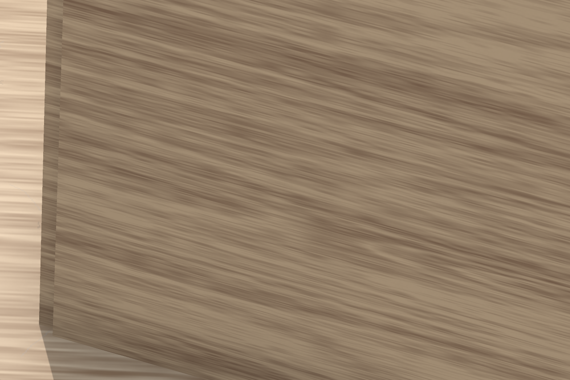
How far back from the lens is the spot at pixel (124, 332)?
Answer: 72 centimetres
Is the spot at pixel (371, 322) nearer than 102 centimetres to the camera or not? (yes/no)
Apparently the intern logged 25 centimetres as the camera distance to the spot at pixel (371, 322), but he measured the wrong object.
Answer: Yes
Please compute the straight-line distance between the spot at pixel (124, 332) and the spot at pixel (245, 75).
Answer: 14 centimetres
